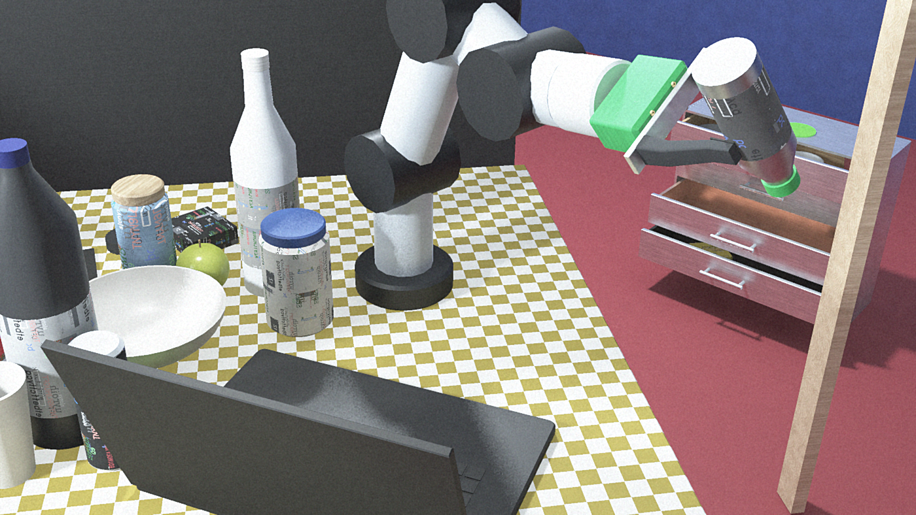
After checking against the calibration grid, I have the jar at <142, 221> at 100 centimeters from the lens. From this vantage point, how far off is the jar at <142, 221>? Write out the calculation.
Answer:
Depth = 100.0 cm (your figure)
There's nothing to calculate: the depth is 100.0 cm.
